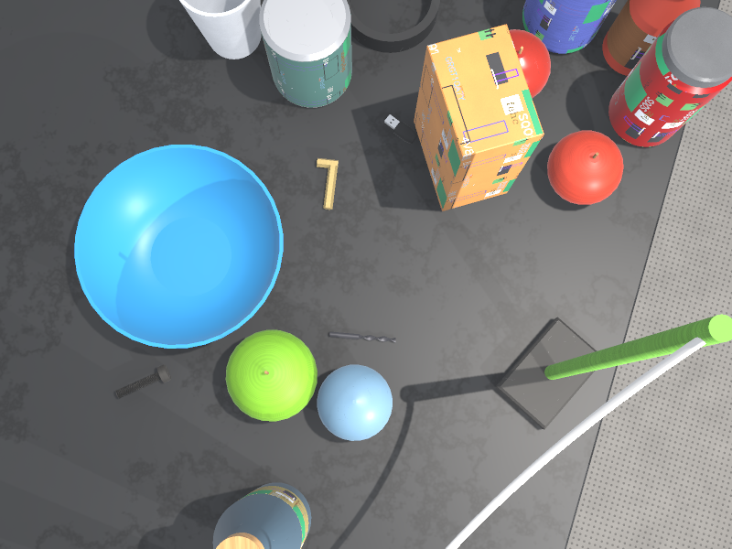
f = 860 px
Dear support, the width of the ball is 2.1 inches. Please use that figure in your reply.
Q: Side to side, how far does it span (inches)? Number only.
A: 2.1
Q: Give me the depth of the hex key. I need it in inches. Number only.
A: 26.9
